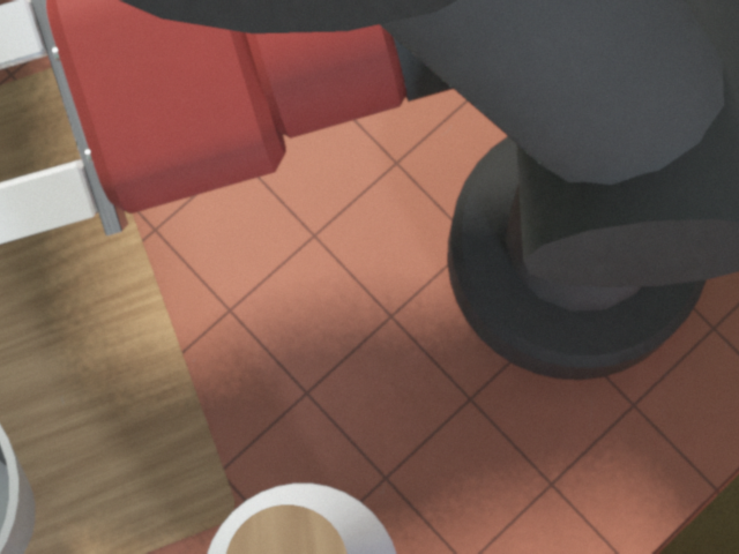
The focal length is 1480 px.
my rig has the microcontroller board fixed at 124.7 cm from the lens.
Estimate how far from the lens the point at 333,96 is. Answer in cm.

Estimated at 47.6 cm.

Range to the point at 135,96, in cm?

It's 47 cm away.

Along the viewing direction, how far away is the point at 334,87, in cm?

47.3 cm from the camera.

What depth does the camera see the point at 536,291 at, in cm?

Roughly 57 cm.

